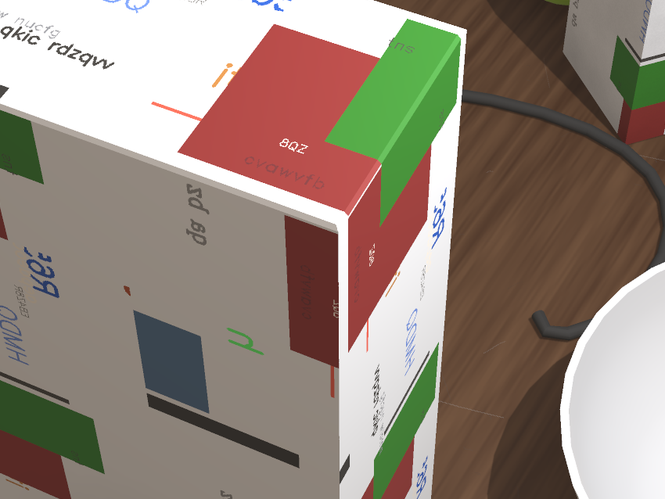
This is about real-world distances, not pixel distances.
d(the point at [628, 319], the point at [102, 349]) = 0.29 m
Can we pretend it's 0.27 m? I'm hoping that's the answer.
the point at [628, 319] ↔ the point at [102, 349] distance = 0.29 m
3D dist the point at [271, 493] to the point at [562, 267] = 0.33 m
